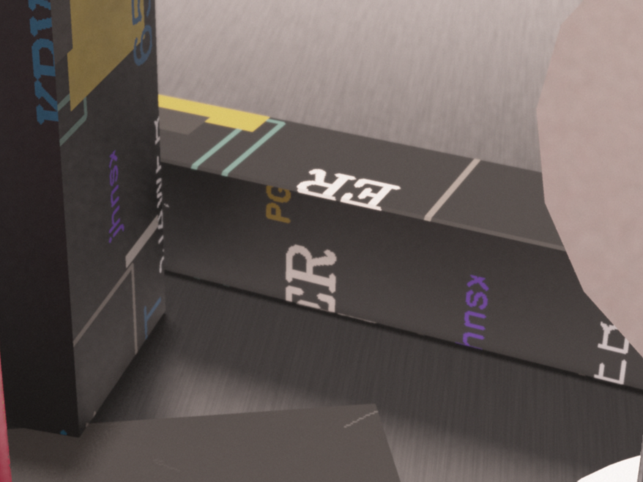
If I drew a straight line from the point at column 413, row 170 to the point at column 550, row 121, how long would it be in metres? ~0.194 m
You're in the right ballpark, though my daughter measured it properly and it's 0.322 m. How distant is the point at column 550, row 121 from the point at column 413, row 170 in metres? 0.322 m
